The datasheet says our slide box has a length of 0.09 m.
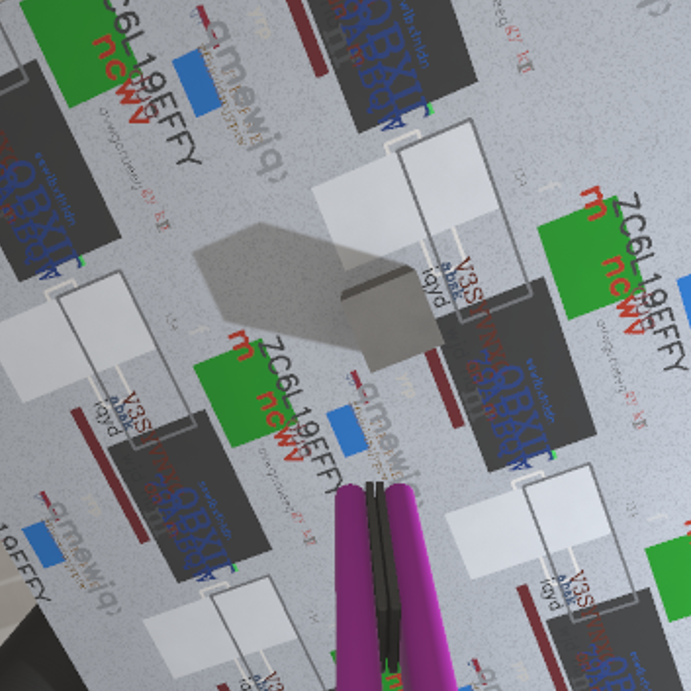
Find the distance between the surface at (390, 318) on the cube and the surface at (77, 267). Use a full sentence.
Measured point to point, the surface at (390, 318) on the cube and the surface at (77, 267) are 0.193 m apart.
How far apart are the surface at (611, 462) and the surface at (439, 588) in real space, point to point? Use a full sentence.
A string stretched from the surface at (611, 462) to the surface at (439, 588) would measure 0.14 m.
